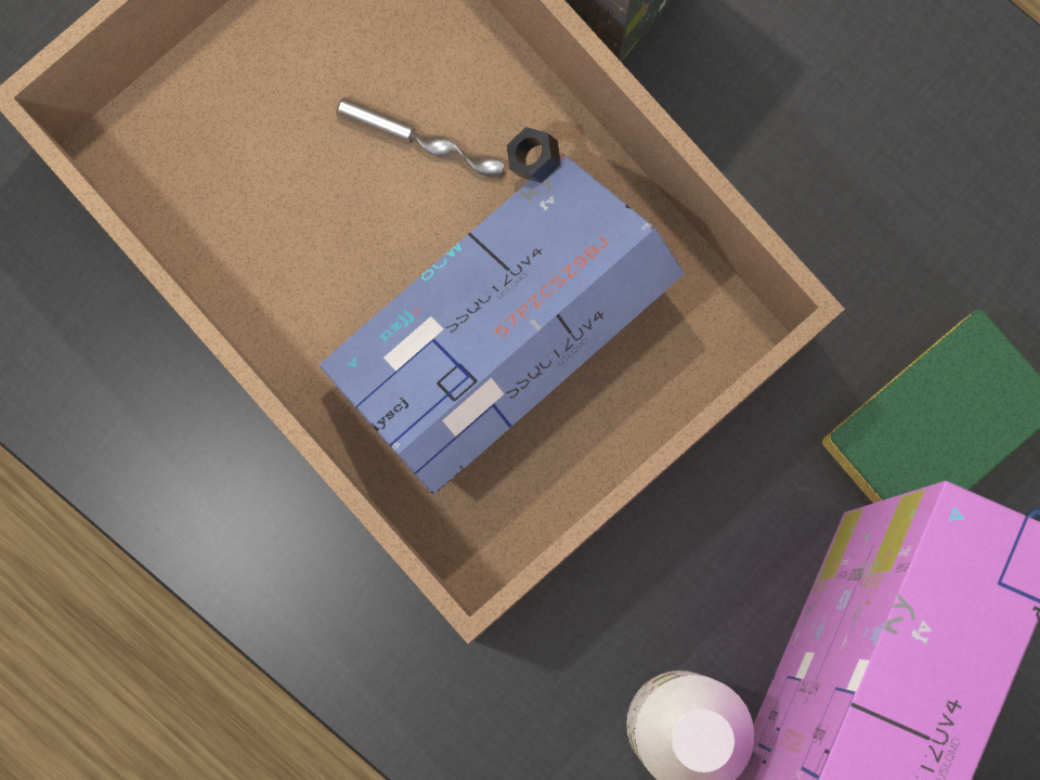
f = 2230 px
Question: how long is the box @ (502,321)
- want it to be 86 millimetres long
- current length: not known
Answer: around 181 millimetres

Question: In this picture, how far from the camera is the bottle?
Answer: around 1086 millimetres

